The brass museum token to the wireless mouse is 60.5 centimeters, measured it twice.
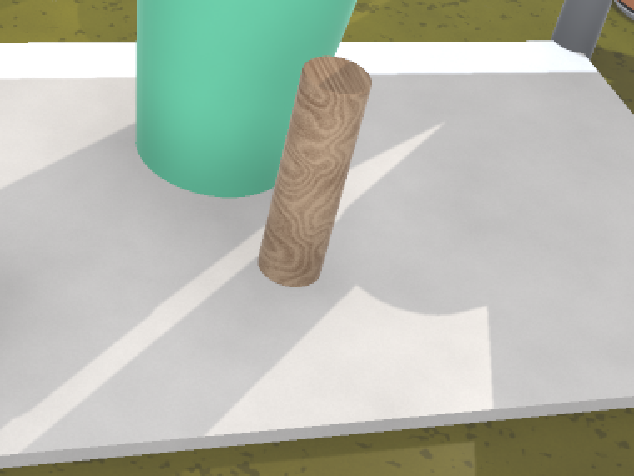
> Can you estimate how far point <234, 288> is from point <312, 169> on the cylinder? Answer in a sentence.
That's roughly 5 centimeters.
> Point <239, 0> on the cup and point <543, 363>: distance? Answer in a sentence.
I get 14.8 centimeters.
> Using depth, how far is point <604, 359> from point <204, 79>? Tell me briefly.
approx 15.6 centimeters
